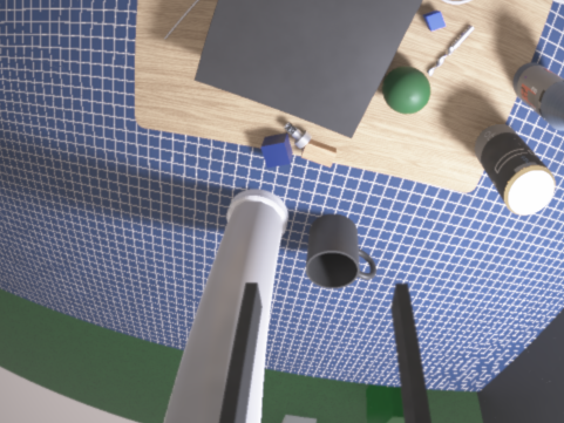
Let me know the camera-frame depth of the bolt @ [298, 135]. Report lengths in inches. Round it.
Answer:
Approximately 18 inches
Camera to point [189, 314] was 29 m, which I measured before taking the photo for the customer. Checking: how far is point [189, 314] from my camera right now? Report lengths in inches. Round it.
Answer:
I think there's been a mix-up: it looks like 29 inches, not 29 m.
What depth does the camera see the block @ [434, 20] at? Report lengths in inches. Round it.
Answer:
Approximately 14 inches
